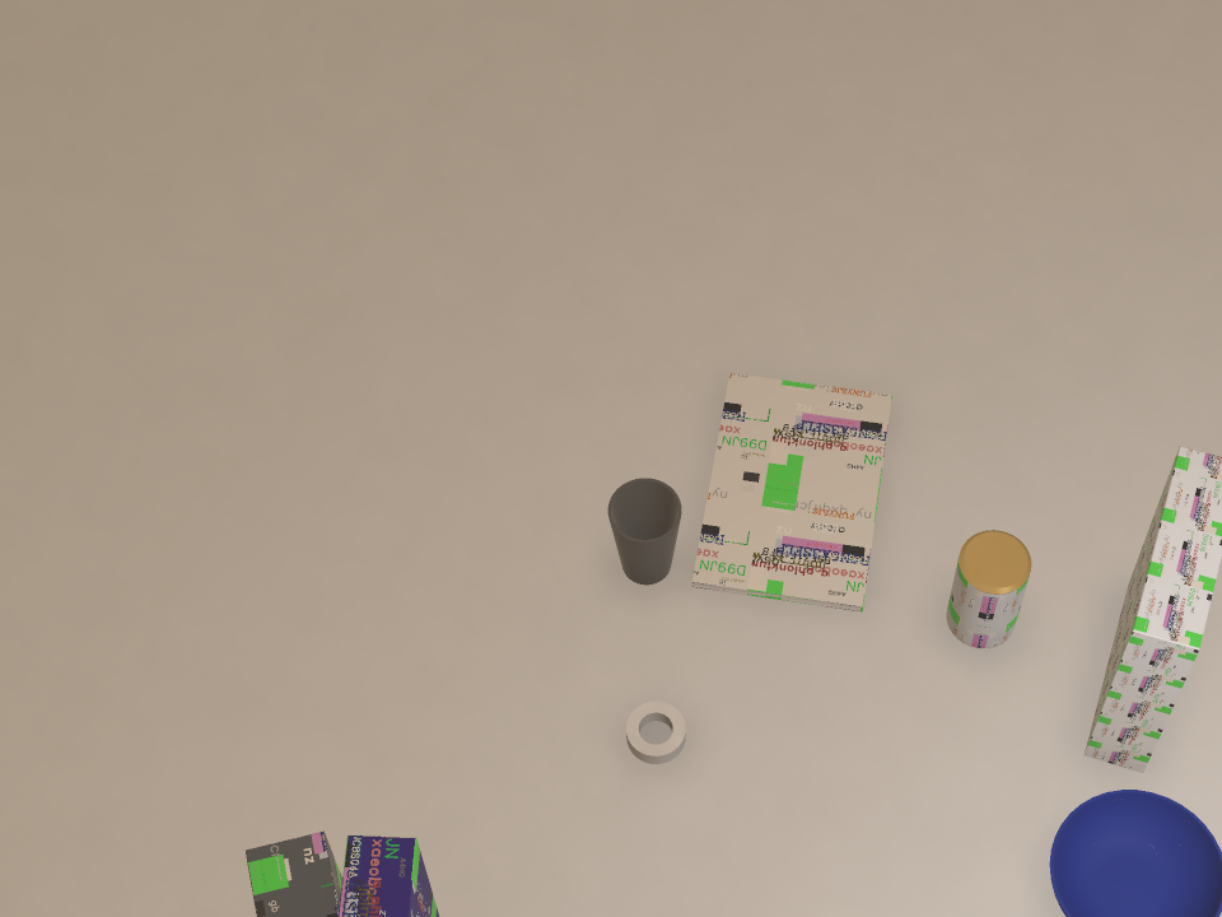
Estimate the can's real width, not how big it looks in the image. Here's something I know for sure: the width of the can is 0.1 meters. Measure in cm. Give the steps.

Real span ≈ 10.0 cm (from the question)
Answer: 10.0 cm
